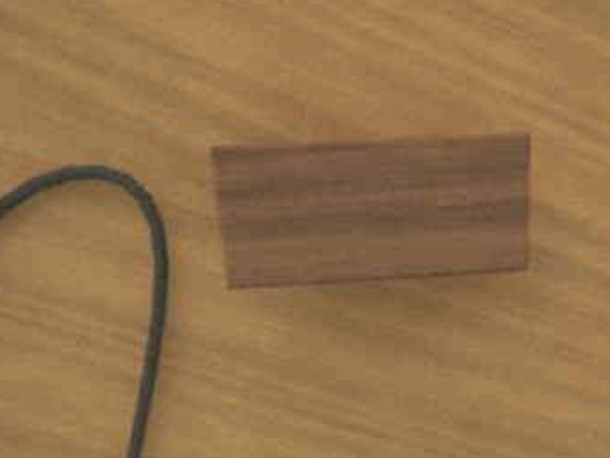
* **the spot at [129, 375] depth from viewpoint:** 21 centimetres
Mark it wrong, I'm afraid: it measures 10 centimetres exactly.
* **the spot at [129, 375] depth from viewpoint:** 10 centimetres
